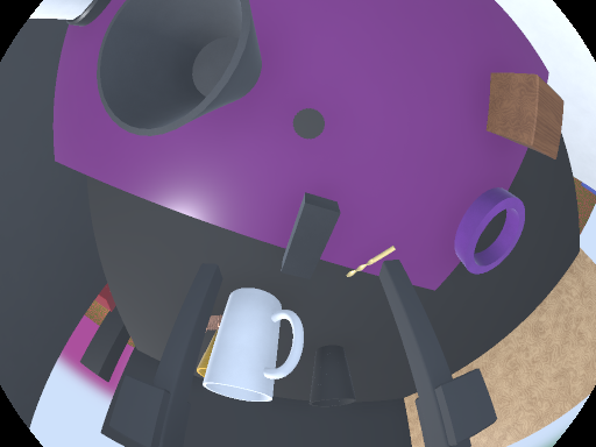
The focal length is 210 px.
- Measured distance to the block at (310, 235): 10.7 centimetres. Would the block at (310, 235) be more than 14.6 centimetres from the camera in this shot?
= nope
